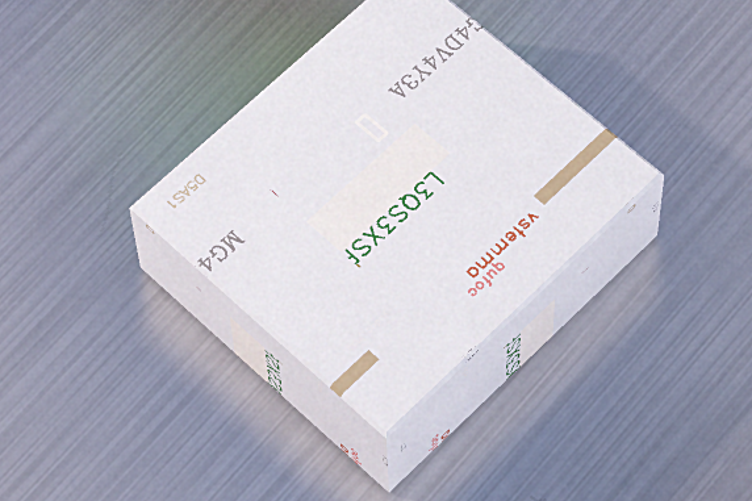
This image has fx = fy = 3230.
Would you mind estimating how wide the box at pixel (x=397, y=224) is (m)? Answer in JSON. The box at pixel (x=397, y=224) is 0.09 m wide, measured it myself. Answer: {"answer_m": 0.09}
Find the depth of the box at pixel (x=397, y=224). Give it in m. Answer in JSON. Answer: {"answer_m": 0.69}
